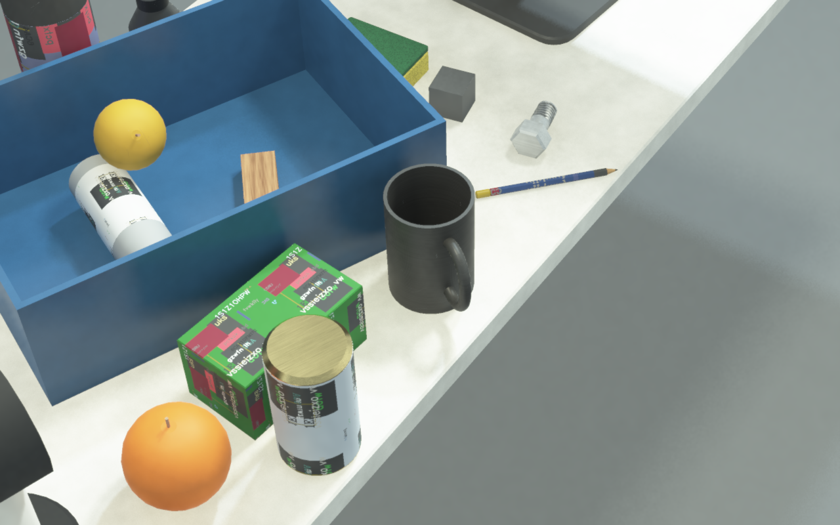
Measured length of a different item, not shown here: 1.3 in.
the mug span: 5 in.
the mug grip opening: 2.8 in.
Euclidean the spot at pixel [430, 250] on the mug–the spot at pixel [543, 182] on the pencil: 7.7 in.
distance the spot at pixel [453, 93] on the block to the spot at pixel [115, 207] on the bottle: 13.2 in.
